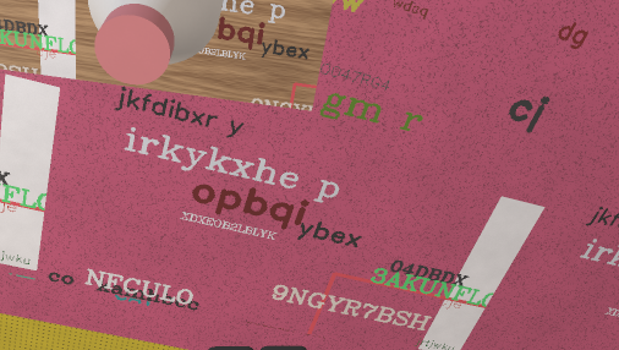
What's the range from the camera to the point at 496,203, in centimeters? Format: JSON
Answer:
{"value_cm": 54.7}
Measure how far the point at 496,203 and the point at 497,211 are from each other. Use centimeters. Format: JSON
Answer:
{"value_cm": 0.7}
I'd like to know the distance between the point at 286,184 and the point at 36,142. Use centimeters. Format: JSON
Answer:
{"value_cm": 18.6}
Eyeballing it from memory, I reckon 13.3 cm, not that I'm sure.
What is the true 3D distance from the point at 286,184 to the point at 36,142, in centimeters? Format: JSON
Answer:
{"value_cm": 18.6}
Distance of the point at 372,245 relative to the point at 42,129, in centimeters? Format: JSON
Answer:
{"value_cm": 26.8}
